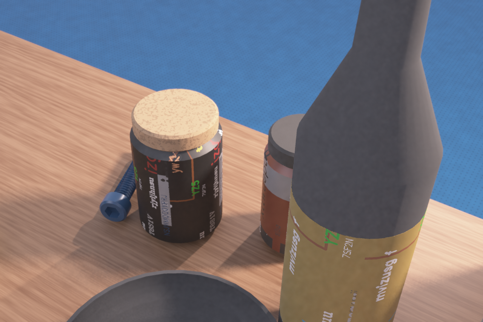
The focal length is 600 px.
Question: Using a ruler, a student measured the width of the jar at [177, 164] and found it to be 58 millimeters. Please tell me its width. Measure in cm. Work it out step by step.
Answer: True size ≈ 5.8 cm, as given
Answer: 5.8 cm
